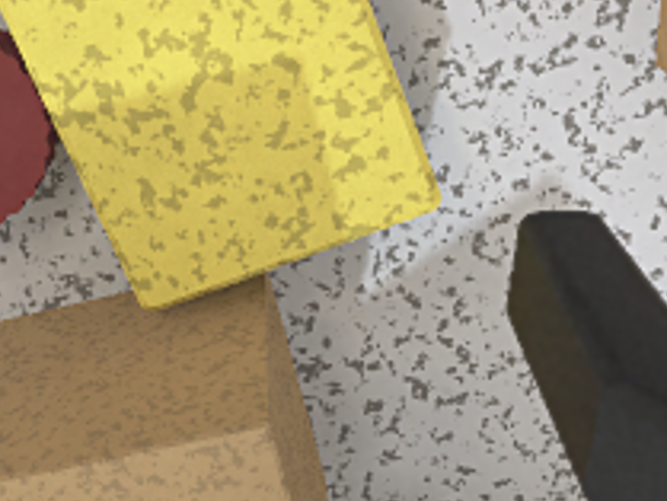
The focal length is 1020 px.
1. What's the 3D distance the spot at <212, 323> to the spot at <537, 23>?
100 millimeters
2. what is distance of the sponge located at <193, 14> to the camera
202 millimeters
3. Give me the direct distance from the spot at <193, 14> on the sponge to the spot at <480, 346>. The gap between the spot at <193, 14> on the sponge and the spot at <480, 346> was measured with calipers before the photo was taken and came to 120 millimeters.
120 millimeters
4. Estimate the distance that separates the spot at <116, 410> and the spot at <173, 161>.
54 millimeters
